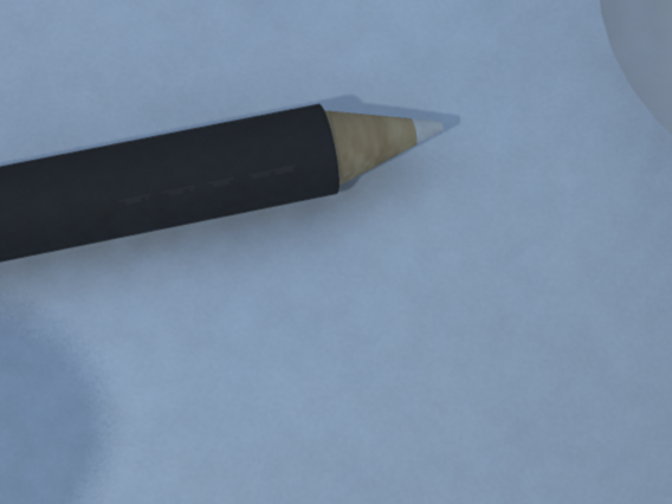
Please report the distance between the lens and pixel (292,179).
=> approximately 0.256 meters
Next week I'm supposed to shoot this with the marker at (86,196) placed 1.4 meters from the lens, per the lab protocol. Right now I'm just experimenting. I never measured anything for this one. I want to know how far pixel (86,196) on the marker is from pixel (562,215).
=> approximately 0.068 meters
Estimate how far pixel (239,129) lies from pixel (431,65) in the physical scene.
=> approximately 0.036 meters
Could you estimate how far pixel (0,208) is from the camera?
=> approximately 0.249 meters
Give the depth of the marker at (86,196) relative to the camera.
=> approximately 0.251 meters
